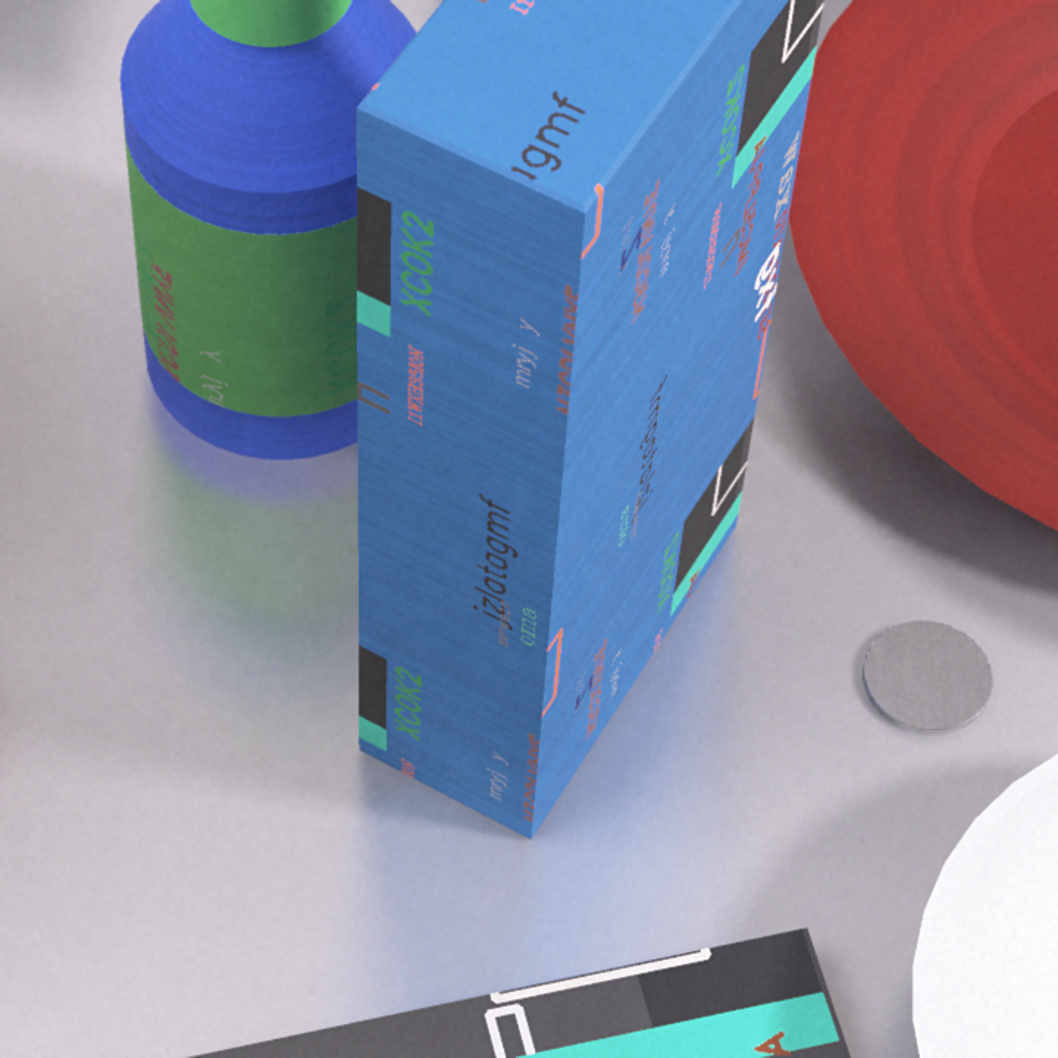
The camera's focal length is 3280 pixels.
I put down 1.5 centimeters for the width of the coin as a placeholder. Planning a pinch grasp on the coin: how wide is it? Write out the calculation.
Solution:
Distance ≈ 63.3 cm
Opposite edges: (865, 656), (988, 697)
Size in the image = √((988 − 865)² + (697 − 656)²) = 130 px
Physical size = distance × size in the image / focal length = 63.3 × 130 / 3280 = 2.5 cm
